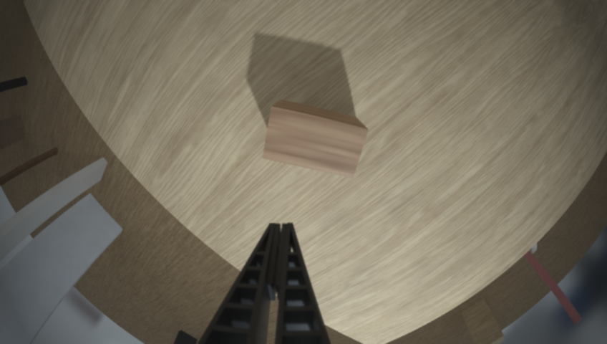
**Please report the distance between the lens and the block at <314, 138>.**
The block at <314, 138> sits about 145 mm away.

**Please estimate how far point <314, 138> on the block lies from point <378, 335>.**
~362 mm

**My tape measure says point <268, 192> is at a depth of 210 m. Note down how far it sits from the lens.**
210 m can't be right. It looks like about 211 mm.

